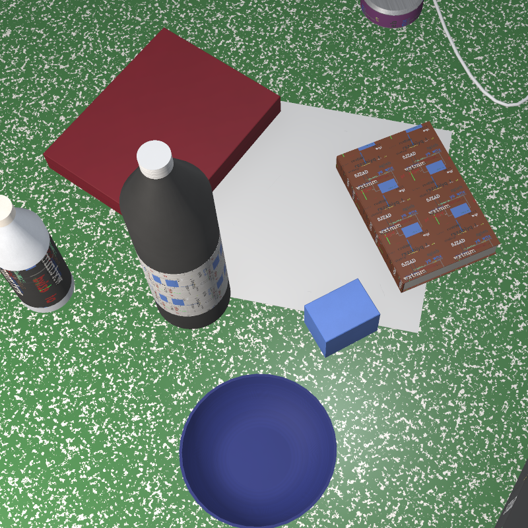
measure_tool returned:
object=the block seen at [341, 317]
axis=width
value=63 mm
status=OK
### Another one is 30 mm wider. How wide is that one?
93 mm

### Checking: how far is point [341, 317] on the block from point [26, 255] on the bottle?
279 mm

